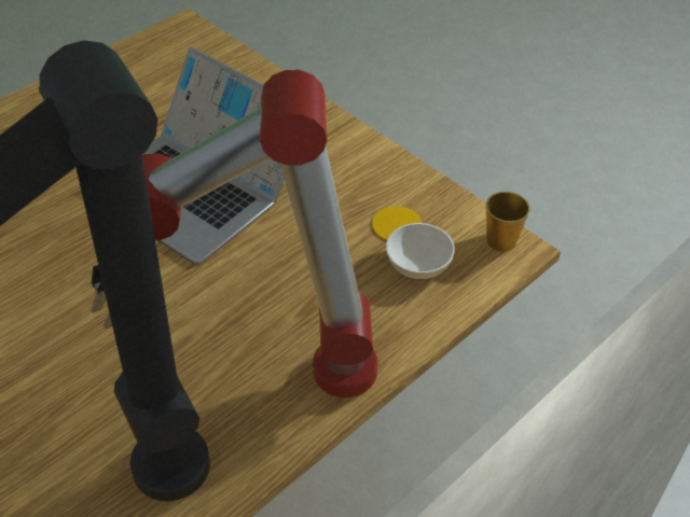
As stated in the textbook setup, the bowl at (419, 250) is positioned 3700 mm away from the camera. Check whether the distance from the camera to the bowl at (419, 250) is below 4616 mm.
Yes.
